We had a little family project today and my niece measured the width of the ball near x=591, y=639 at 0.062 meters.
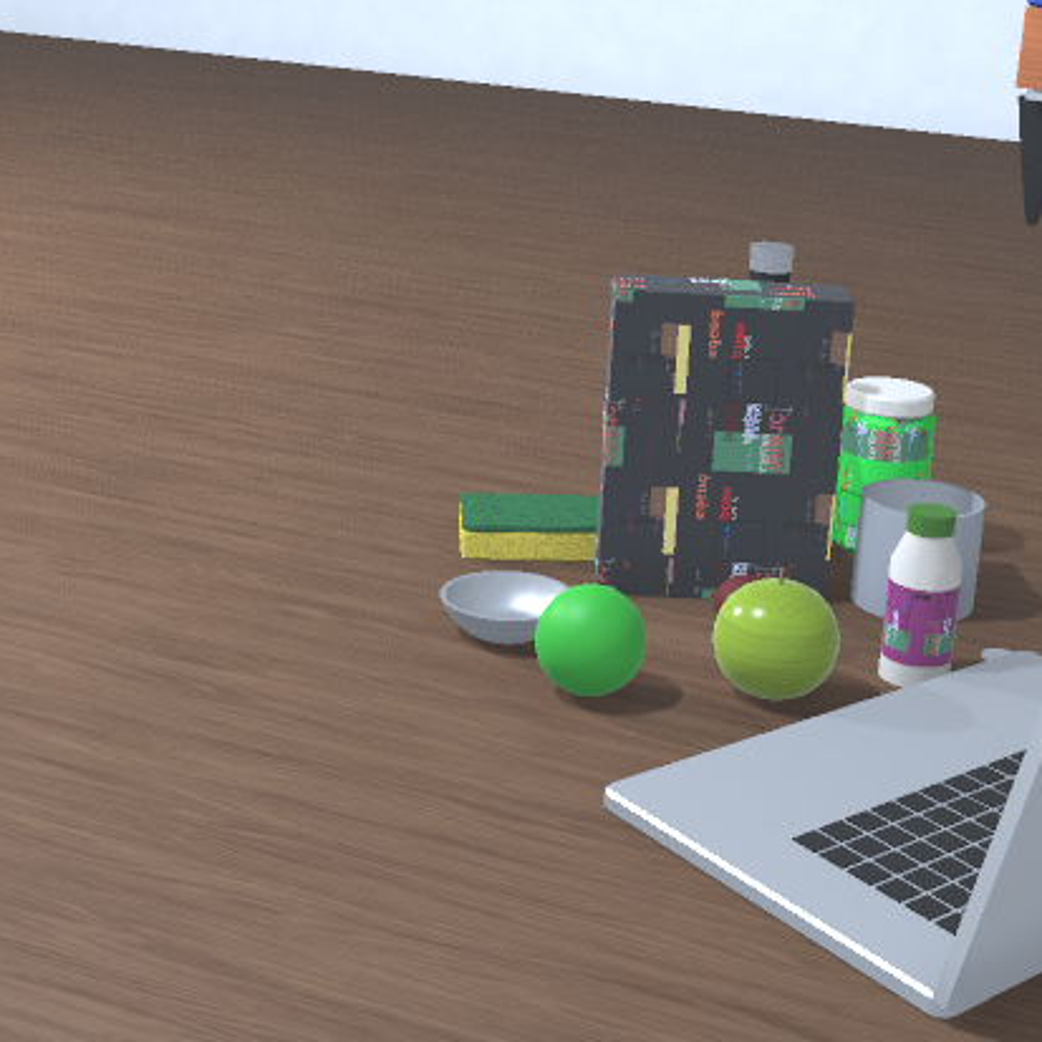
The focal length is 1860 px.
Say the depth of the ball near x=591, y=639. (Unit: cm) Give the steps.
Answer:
Real span ≈ 6.2 cm (from the question)
Edges: (536, 639), (644, 639)
Span in pixels = 644 − 536 = 108 px
Depth = focal length × real span / span in pixels = 1860 × 6.2 / 108 = 106.8 cm
